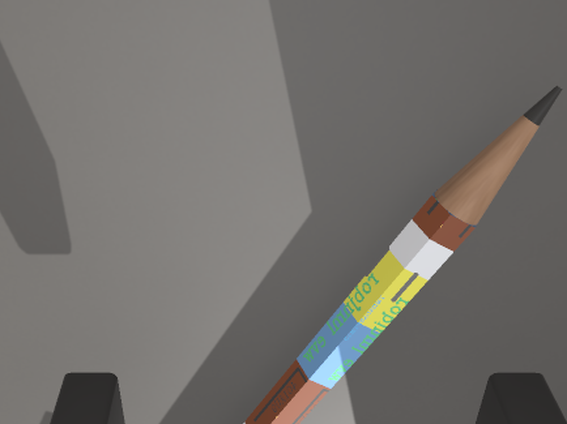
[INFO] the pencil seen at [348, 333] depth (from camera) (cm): 11.5
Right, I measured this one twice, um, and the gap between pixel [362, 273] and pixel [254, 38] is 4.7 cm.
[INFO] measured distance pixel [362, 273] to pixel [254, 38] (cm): 4.7
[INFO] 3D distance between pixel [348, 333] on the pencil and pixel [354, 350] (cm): 0.4
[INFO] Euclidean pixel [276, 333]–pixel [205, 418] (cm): 2.8
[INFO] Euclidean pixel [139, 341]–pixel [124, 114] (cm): 4.7
